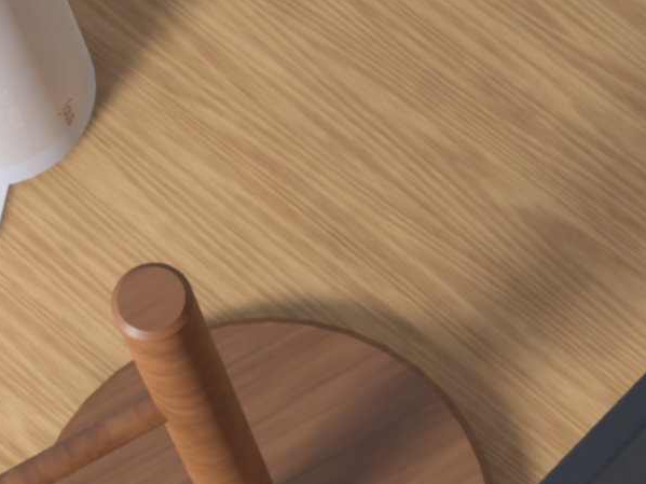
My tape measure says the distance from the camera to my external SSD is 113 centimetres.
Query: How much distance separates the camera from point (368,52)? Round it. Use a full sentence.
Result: Point (368,52) is at a depth of 135 centimetres.
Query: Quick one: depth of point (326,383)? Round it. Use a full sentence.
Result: The depth at point (326,383) is 129 centimetres.
